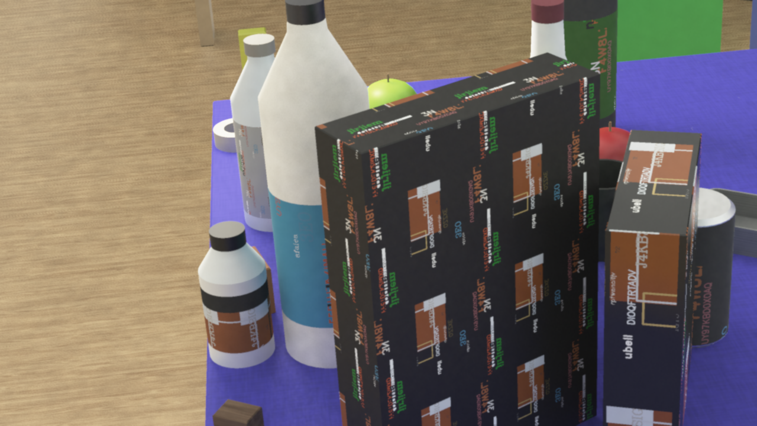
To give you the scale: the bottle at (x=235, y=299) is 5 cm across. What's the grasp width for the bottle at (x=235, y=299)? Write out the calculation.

Actual size = 5.0 cm, as given
Answer: 5.0 cm
